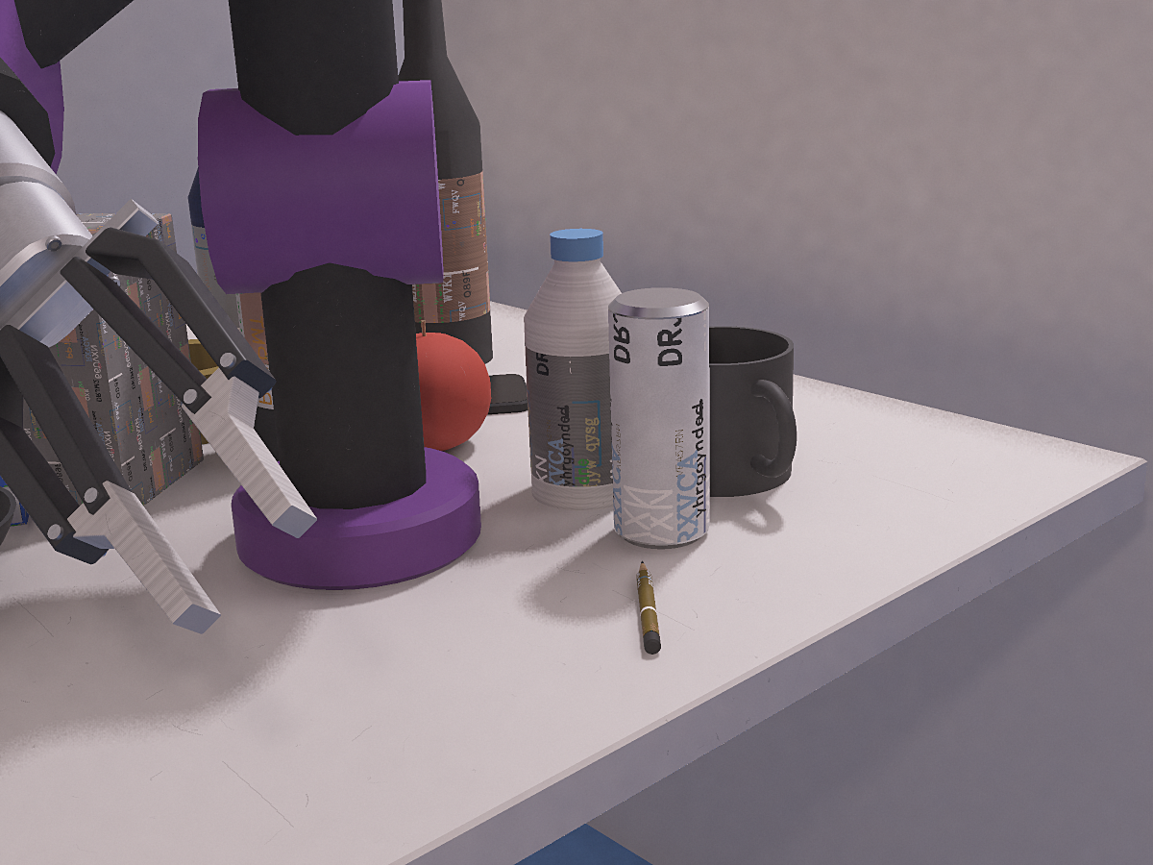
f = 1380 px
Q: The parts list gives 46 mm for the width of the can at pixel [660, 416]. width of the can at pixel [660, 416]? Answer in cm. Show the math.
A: Real size ≈ 4.6 cm, as given
Answer: 4.6 cm
